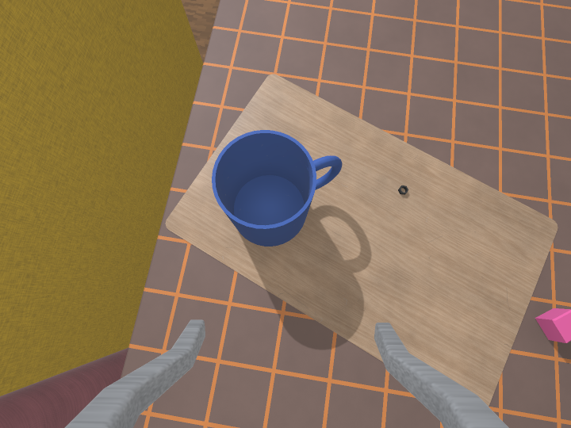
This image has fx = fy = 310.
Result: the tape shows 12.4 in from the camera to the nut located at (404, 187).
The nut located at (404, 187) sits 12.4 in from the camera.
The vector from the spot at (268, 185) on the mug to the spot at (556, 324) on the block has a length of 11.2 in.
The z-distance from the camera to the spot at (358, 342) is 11.1 in.
